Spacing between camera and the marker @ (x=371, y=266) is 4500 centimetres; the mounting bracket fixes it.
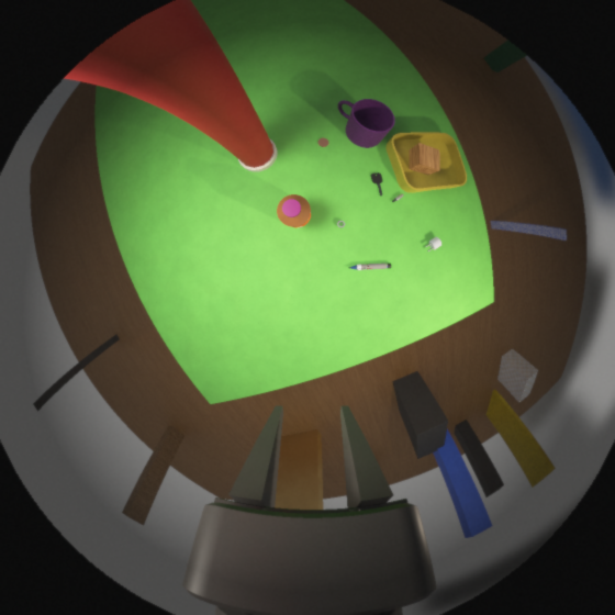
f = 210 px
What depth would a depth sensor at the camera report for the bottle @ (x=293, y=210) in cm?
31.2 centimetres.
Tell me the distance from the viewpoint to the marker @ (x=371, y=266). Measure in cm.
4500 centimetres can't be right. It looks like about 46.3 centimetres.
